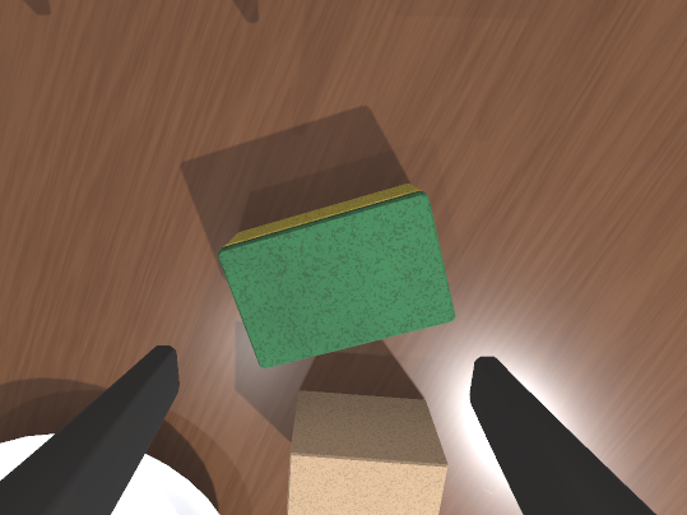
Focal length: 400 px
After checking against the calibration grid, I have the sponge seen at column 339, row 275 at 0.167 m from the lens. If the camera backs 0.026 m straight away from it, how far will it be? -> 0.193 m.
